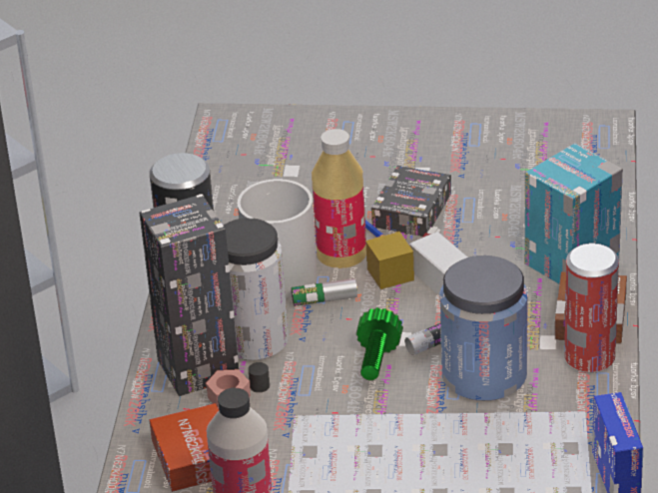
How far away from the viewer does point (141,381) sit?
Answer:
7.8 ft, roughly.
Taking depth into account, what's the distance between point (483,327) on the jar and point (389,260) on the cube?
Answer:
About 0.8 ft, straight-line.
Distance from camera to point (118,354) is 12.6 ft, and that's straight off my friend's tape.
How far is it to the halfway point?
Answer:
It works out to 6.3 ft.
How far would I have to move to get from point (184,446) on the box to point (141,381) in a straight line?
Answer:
It comes to 0.5 ft.
